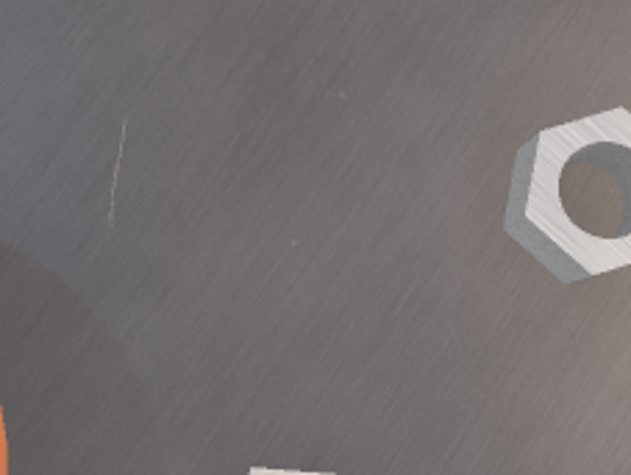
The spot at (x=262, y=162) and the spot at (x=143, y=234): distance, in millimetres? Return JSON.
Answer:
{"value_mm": 25}
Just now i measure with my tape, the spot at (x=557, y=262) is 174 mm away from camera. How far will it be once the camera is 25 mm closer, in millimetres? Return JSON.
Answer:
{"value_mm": 149}
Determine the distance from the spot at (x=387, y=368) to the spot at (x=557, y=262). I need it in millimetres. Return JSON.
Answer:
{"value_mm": 35}
